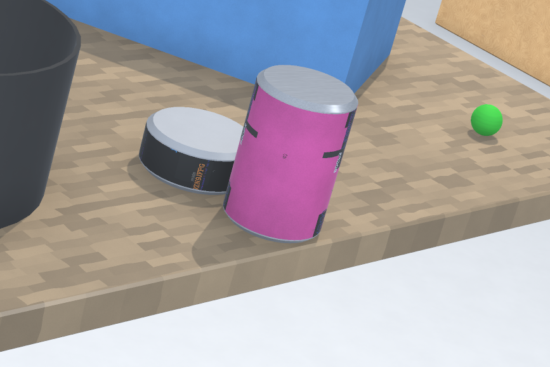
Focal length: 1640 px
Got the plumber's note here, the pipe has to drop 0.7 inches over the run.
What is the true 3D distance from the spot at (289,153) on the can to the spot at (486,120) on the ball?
14.3 inches
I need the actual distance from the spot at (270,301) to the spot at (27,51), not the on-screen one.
58.7 inches
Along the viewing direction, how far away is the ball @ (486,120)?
57 inches
